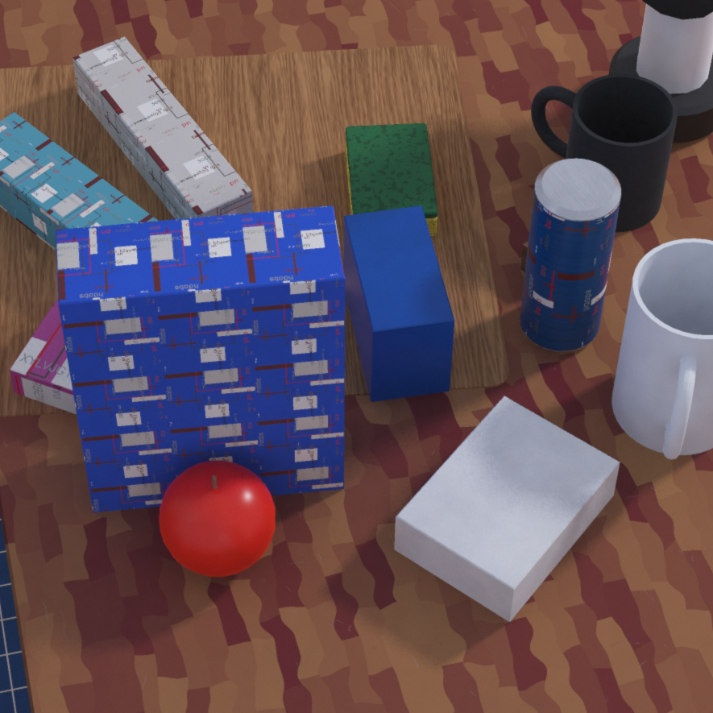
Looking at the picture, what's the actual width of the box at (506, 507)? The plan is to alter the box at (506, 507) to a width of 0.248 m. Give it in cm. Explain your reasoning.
Depth ≈ 118.1 cm
Edge pixels: (443, 580), (565, 431)
Size in pixels = sqrt((565 - 443)^2 + (580 - 431)^2) = 193 px
Focal length ≈ 1950 px
True size = depth * size in pixels / focal length = 118.1 * 193 / 1950 = 11.7 cm
